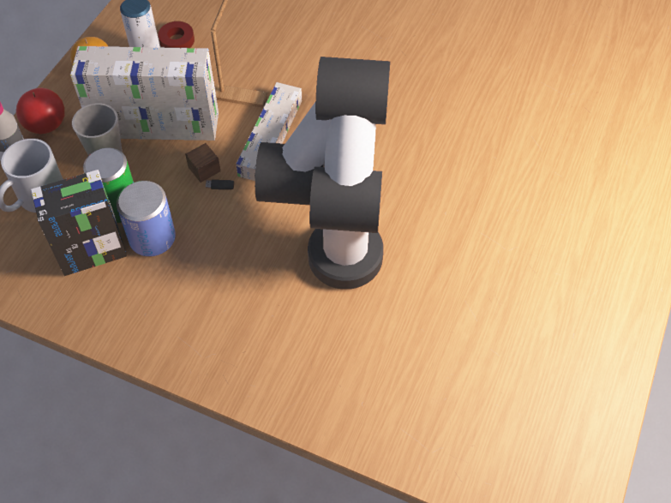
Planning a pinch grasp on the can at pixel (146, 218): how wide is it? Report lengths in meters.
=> 0.07 m.
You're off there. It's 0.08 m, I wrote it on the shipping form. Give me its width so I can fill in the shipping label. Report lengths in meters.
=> 0.08 m.
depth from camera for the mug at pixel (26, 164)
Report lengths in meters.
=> 1.69 m.
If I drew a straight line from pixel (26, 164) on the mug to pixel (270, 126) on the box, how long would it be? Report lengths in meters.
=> 0.46 m.
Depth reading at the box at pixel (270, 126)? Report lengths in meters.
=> 1.76 m.
